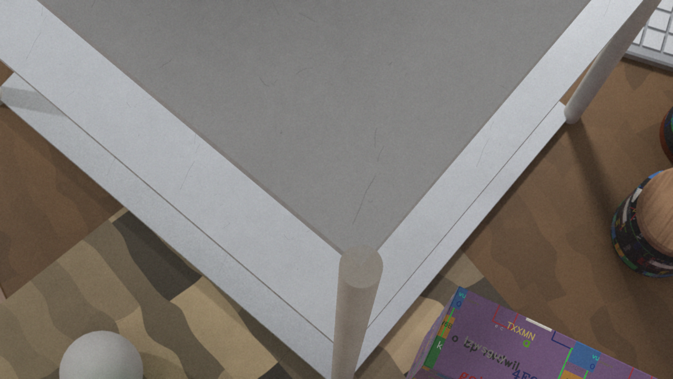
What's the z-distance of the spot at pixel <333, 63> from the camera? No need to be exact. 0.48 m.
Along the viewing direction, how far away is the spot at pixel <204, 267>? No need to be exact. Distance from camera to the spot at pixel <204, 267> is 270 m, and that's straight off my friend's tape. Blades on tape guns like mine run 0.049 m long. I think there's been a mix-up: it looks like 1.07 m, not 270 m.
